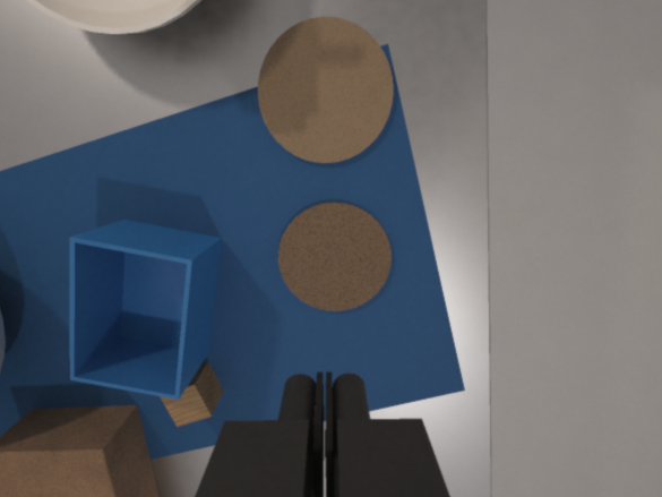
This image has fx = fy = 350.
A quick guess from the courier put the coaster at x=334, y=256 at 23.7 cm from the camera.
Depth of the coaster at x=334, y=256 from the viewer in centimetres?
26.9 cm
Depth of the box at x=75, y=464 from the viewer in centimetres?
26.9 cm
